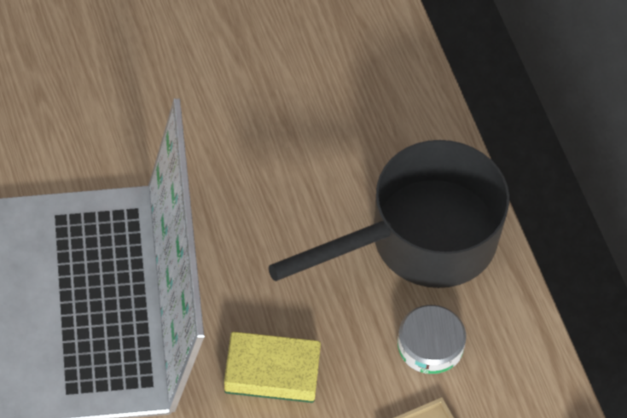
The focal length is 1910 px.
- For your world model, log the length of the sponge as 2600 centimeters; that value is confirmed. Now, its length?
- That 2600 centimeters doesn't fit this picture. I'd estimate 11 centimeters.
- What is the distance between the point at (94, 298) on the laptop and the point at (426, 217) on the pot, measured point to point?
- 45 centimeters
